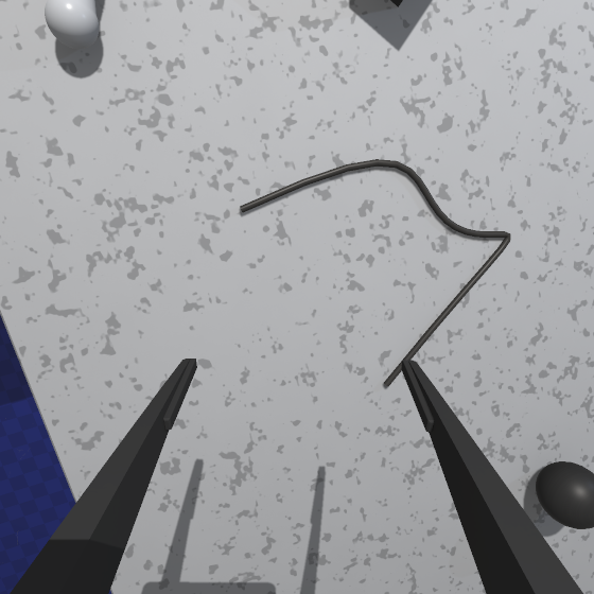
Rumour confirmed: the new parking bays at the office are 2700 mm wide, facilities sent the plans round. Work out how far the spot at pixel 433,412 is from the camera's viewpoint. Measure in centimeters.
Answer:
10.8
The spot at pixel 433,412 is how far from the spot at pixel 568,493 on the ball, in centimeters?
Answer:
23.5
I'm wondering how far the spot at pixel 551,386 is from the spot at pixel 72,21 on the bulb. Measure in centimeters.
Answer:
37
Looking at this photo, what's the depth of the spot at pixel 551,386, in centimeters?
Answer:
28.9
